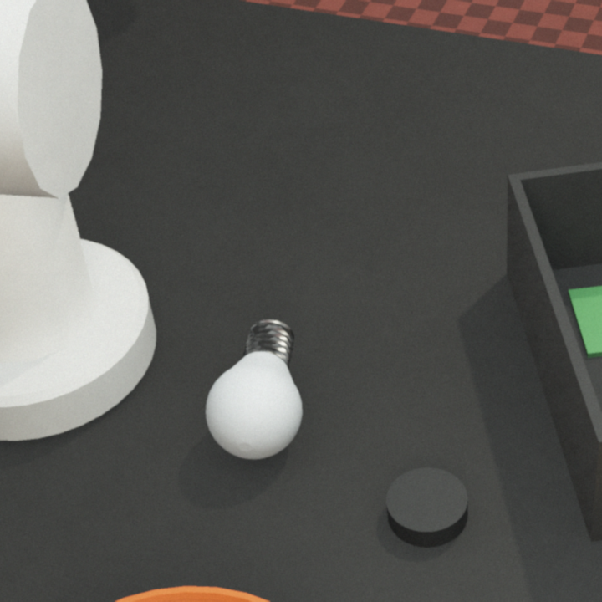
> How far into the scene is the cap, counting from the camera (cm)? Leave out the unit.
69.3
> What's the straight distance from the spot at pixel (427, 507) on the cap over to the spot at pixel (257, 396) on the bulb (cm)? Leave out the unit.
10.2
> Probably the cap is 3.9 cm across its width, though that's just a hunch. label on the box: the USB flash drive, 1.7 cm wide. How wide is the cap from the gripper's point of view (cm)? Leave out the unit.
4
